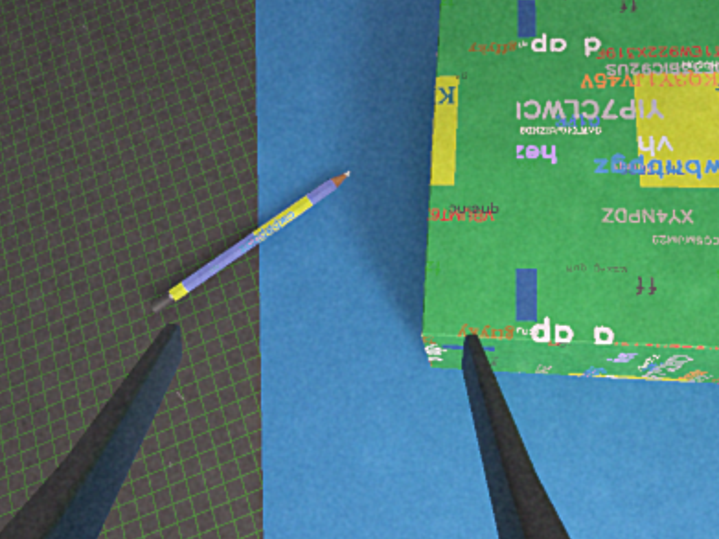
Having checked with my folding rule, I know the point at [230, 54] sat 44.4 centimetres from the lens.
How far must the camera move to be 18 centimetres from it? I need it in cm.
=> 26.4 centimetres
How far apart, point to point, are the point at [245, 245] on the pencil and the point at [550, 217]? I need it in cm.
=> 18.2 centimetres
